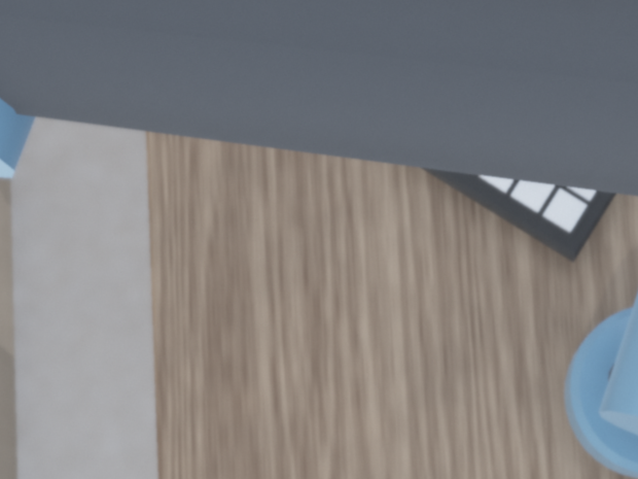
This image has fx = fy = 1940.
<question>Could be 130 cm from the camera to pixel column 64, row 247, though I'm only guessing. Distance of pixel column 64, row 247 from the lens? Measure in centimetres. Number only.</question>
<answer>185</answer>
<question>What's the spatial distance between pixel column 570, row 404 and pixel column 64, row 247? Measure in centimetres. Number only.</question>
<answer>98</answer>
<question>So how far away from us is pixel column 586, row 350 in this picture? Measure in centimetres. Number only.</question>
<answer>94</answer>
